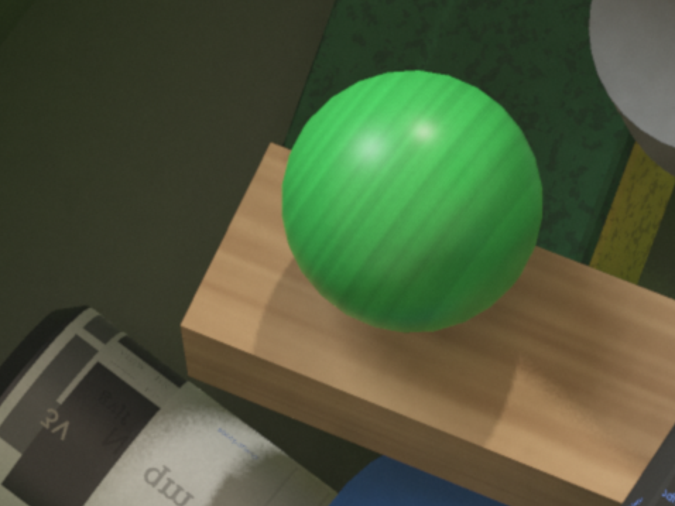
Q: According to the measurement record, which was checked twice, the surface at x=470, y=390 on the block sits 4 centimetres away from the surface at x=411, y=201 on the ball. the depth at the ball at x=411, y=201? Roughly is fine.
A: 58 centimetres.
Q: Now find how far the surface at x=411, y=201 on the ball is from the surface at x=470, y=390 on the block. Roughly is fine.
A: 4 centimetres.
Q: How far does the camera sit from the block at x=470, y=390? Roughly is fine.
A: 61 centimetres.
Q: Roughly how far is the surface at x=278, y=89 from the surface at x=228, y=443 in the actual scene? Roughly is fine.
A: 8 centimetres.
